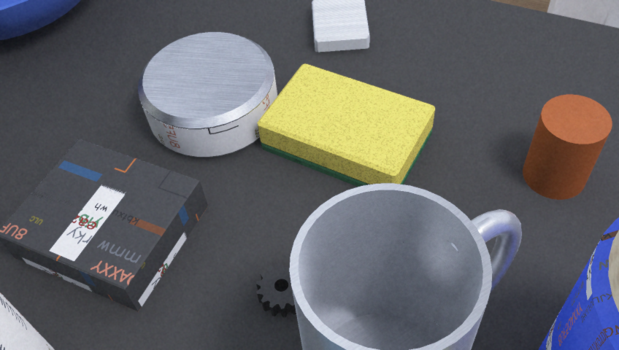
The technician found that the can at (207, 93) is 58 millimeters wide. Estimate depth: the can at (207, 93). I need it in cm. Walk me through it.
Real size ≈ 5.8 cm (given)
Endpoints: (143, 108), (275, 81)
Size in pixels = √((275 - 143)² + (108 - 81)²) = 135 px
Focal length ≈ 640 px
Distance = focal length × real size / size in pixels = 640 × 5.8 / 135 = 27.5 cm
